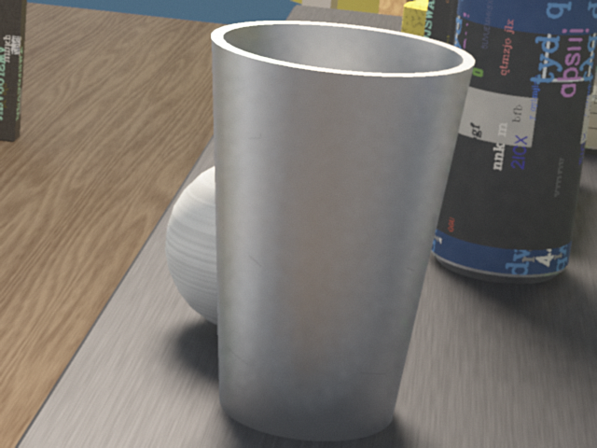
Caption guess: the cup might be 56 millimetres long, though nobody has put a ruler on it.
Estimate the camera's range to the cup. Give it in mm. 484 millimetres
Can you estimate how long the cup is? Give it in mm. 123 millimetres
